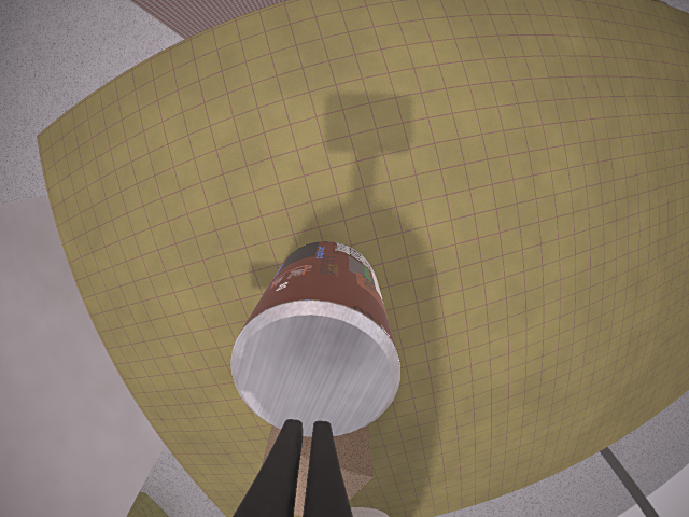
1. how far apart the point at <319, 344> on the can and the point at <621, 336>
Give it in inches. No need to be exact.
13
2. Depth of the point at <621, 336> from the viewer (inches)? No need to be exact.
10
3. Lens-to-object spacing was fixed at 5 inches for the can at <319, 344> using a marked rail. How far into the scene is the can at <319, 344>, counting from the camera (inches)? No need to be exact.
5
